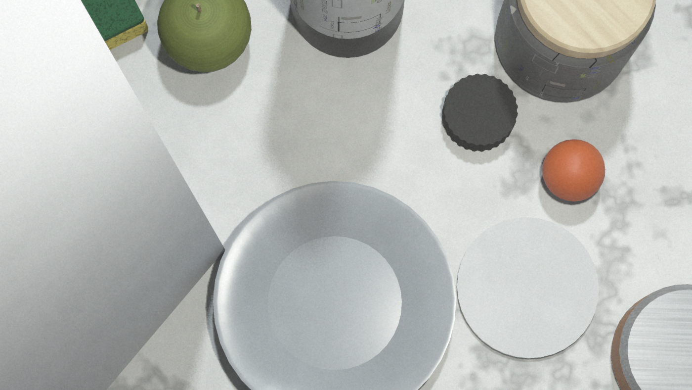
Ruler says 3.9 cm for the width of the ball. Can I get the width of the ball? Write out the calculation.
Actual size ≈ 3.9 cm, as given
No estimate is needed, so the answer is 3.9 cm.
